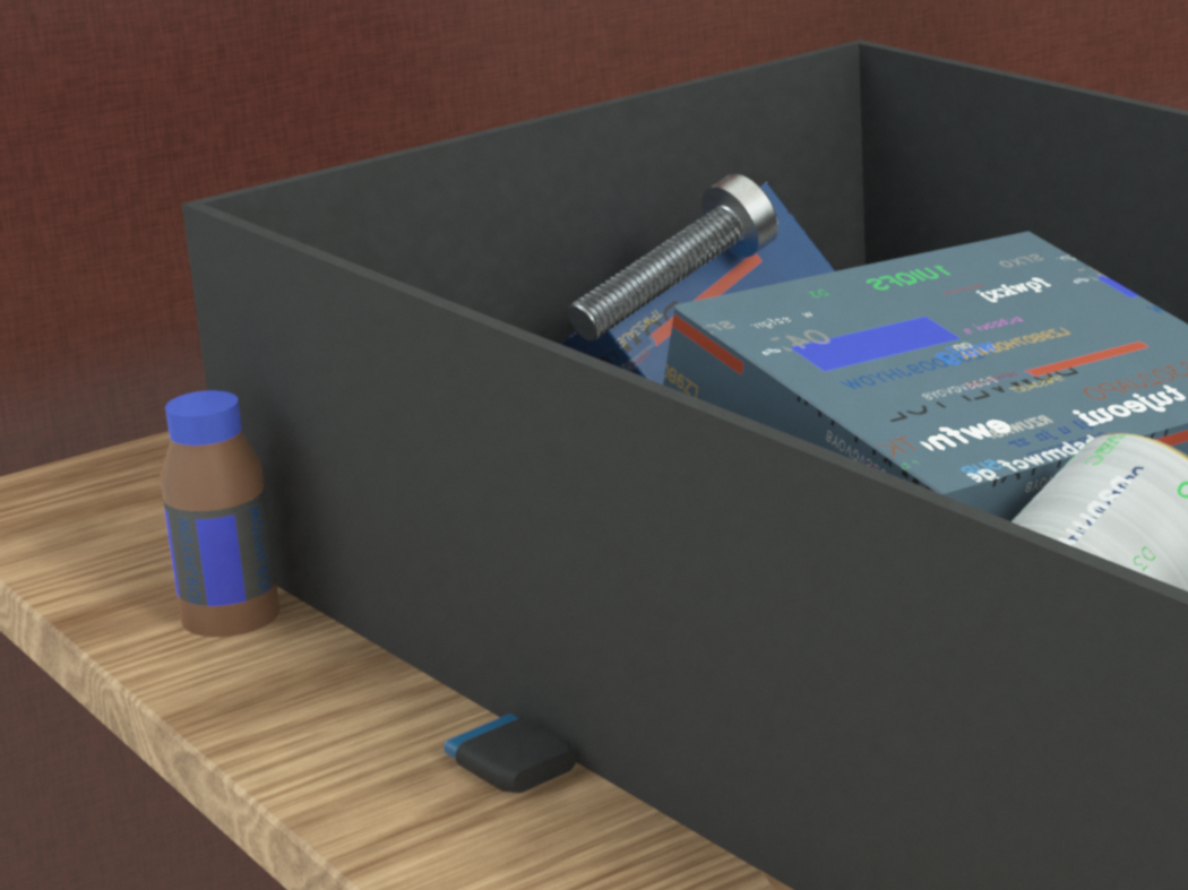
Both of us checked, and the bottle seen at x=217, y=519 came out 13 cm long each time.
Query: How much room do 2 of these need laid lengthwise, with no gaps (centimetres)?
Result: 26 cm
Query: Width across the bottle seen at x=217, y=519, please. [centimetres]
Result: 5 cm
